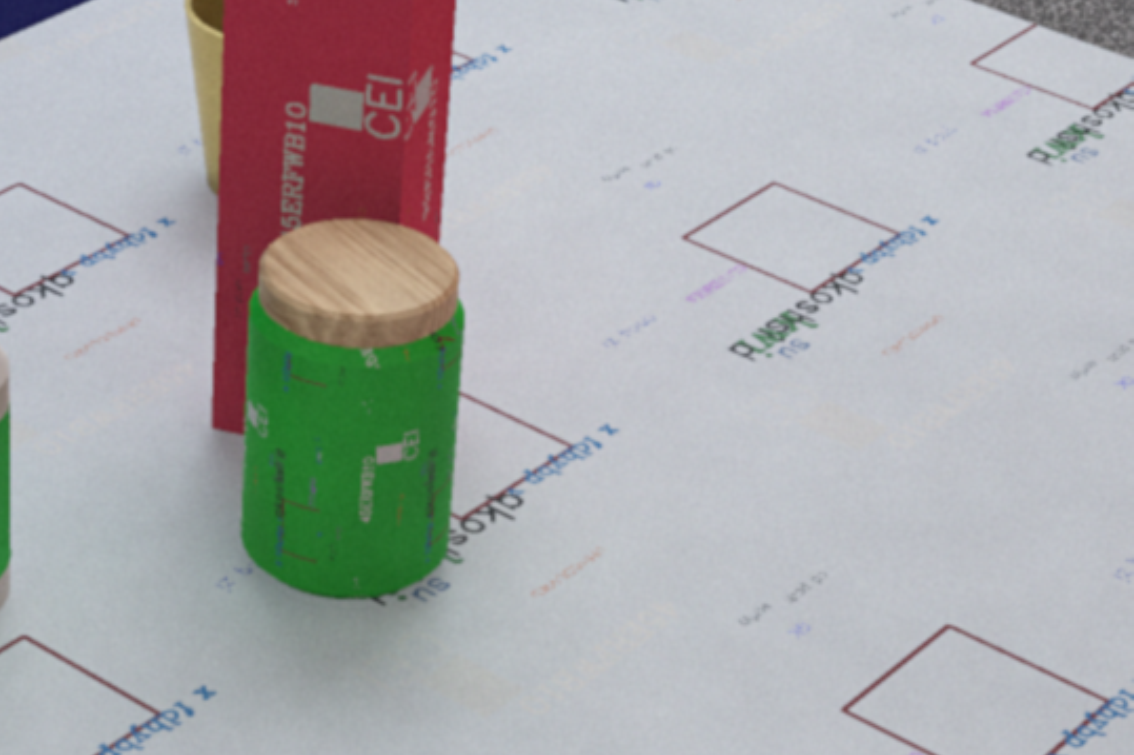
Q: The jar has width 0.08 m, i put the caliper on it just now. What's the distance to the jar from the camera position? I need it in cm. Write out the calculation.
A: Physical span: about 8.0 cm, as given
Endpoints: (247, 405), (457, 413)
Span in pixels = sqrt((457 - 247)^2 + (413 - 405)^2) = 210 px
Focal length: about 3480 px
Distance from the camera = focal length * physical span / span in pixels = 3480 * 8.0 / 210 = 132.6 cm
